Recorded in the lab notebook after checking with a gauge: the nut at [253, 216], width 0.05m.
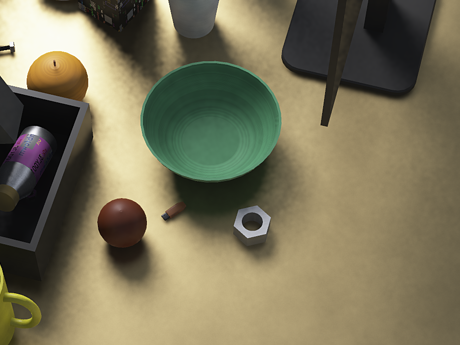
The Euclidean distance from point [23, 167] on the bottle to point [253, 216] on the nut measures 0.34m.
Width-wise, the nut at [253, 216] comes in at 0.05m.
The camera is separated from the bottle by 2.05m.
